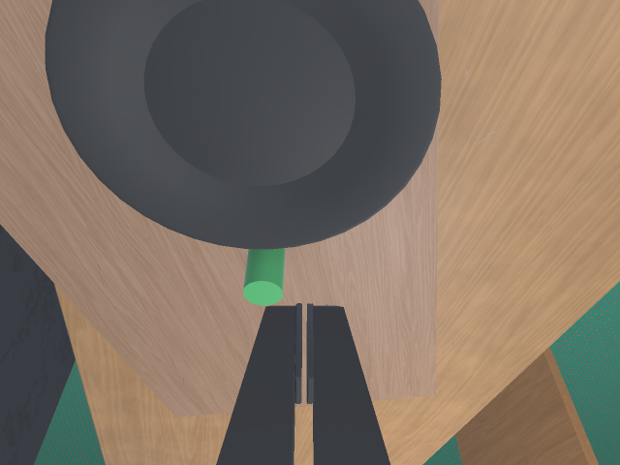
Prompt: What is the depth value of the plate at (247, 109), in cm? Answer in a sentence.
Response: Seen from the camera, the plate at (247, 109) lies at a depth of 31.8 cm.

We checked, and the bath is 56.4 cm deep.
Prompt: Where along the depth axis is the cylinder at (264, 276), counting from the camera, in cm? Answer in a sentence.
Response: The range from the camera to the cylinder at (264, 276) is 37.9 cm.

